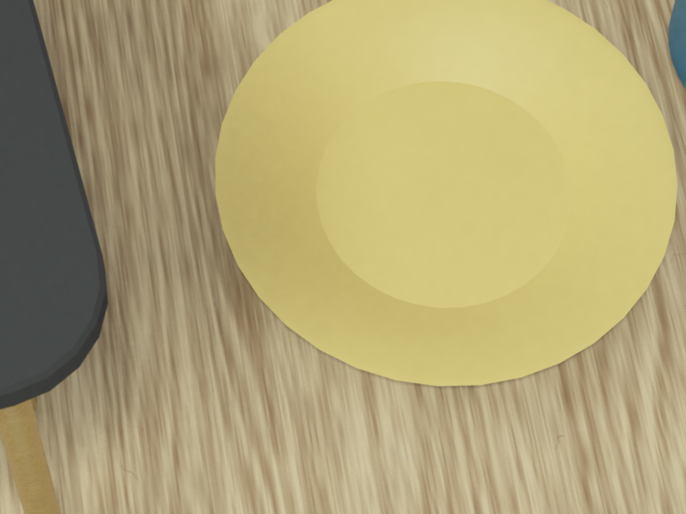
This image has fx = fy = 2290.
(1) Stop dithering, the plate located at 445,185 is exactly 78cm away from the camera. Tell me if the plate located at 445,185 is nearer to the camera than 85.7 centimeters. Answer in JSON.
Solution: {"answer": true}
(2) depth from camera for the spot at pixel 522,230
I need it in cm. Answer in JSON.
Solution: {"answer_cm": 77.3}
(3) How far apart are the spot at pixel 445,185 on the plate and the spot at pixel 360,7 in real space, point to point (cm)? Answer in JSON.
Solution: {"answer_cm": 7.1}
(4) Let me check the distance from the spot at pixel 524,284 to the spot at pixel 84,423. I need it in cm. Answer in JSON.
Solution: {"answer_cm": 15.3}
